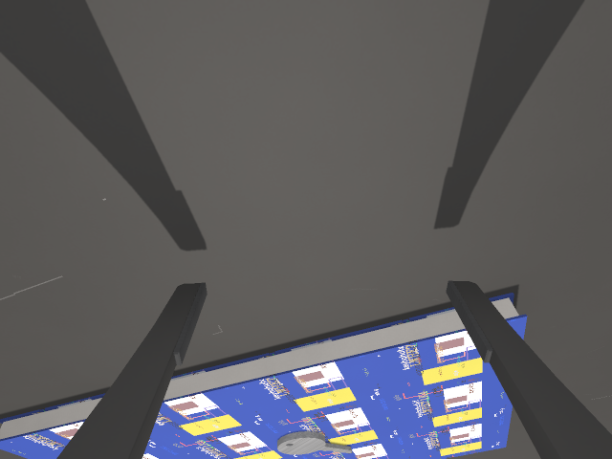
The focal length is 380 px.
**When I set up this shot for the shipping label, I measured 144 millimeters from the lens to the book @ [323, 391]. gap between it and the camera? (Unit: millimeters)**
144

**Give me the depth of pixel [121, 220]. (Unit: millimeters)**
92

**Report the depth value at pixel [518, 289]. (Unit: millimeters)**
126

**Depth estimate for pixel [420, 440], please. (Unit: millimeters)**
192

